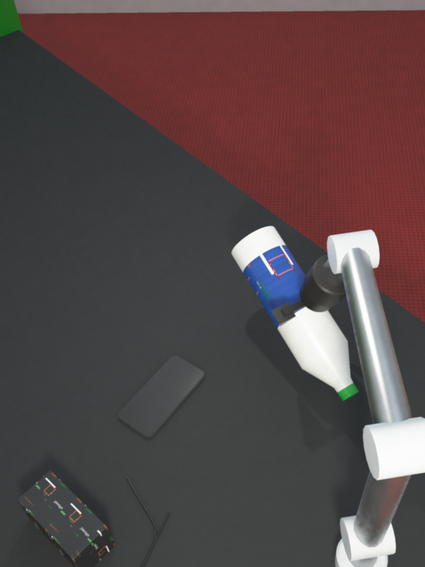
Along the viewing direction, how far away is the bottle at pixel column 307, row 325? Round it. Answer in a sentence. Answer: Seen from the camera, the bottle at pixel column 307, row 325 lies at a depth of 109cm.
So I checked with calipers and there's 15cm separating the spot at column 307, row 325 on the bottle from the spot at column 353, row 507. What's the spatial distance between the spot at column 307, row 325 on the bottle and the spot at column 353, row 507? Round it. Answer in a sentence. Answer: The direct distance between the spot at column 307, row 325 on the bottle and the spot at column 353, row 507 works out to 15cm.
